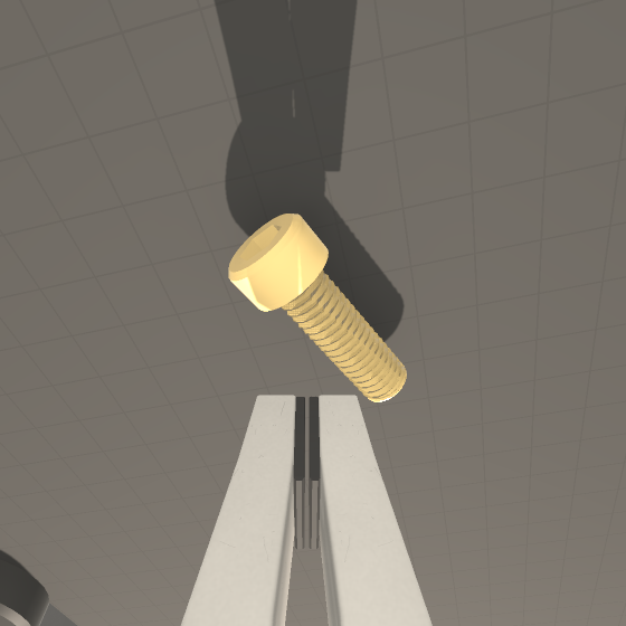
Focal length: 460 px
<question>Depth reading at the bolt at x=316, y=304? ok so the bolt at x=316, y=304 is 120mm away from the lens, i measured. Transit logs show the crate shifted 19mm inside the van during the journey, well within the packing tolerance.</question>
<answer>120mm</answer>
